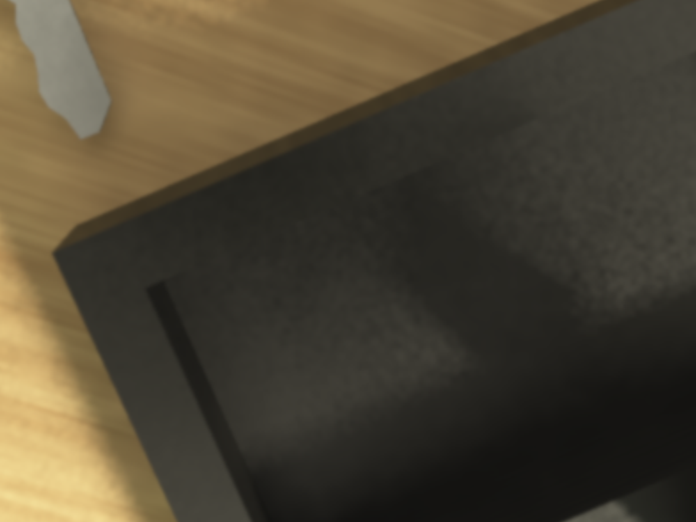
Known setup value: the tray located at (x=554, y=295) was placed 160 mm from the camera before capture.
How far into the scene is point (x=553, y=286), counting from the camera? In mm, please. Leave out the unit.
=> 160
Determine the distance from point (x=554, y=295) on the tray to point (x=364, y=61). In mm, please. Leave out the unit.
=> 42
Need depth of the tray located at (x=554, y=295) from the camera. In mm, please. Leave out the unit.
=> 160
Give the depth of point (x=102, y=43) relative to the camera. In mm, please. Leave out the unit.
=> 150
